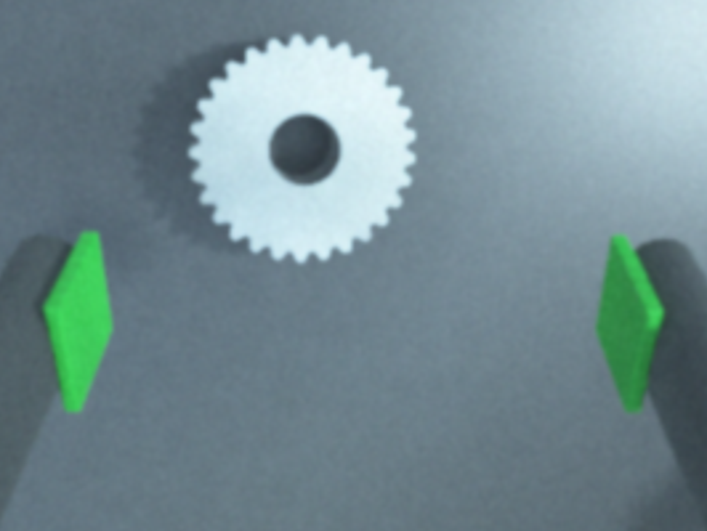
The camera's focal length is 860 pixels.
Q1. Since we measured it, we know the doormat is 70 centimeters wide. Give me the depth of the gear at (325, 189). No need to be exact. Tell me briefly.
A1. Close to 19 centimeters.

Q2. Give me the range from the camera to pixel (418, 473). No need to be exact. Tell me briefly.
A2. Somewhere near 23 centimeters.

